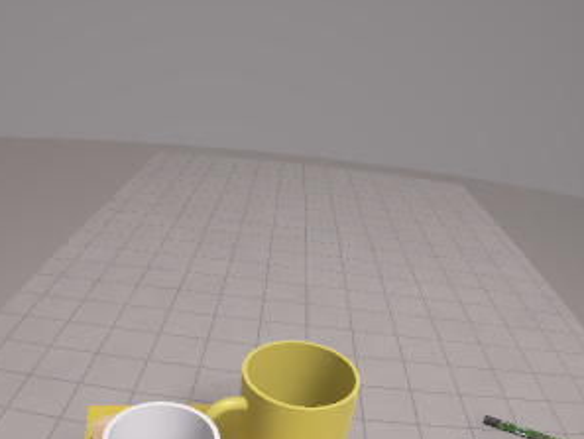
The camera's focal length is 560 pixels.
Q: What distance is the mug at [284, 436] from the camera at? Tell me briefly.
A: About 34.6 cm from the camera.
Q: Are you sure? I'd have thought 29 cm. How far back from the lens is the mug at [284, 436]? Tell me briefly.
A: The depth is 34.6 cm.
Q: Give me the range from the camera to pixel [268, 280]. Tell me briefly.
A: 72.8 cm.
